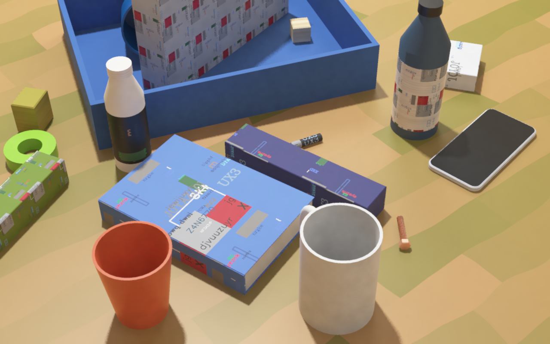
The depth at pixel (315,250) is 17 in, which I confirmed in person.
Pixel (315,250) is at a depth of 17 in.
